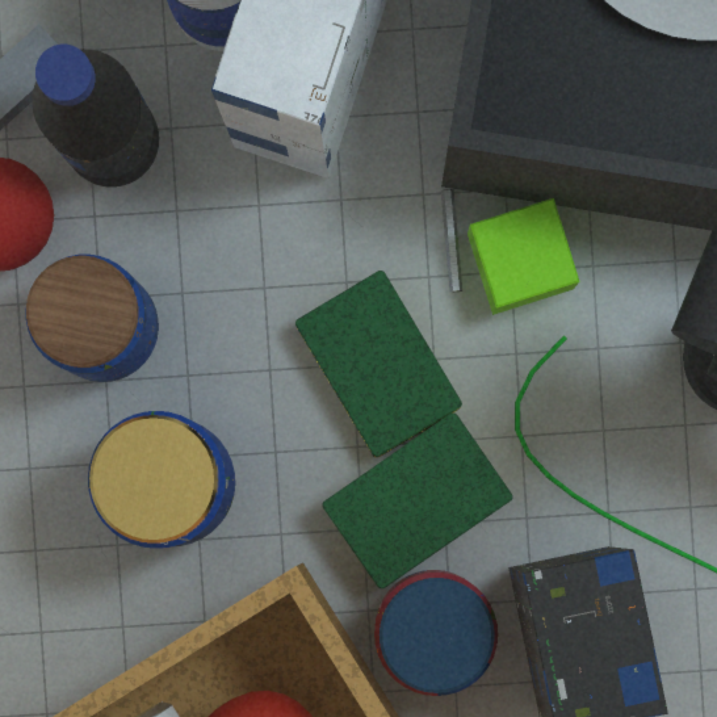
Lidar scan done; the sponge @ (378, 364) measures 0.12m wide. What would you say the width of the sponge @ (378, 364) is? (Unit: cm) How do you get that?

True size ≈ 12.0 cm (as stated)
So the width is 12.0 cm.
